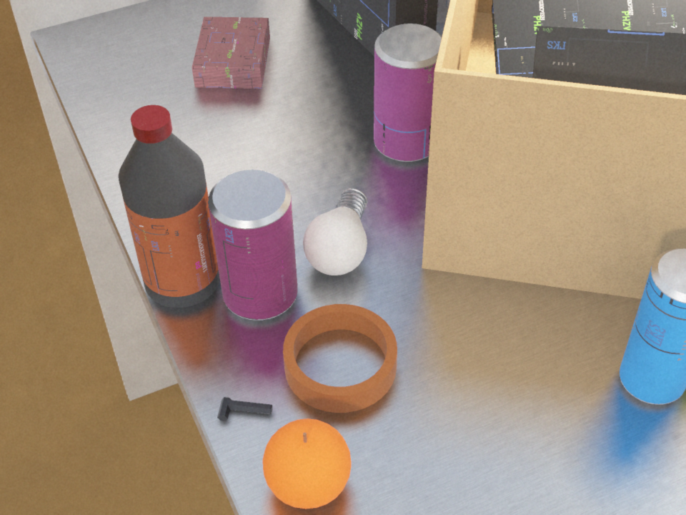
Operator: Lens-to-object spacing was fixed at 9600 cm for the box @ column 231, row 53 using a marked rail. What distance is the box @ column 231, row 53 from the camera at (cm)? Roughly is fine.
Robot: That 9600 cm doesn't fit this picture. I'd estimate 110 cm.
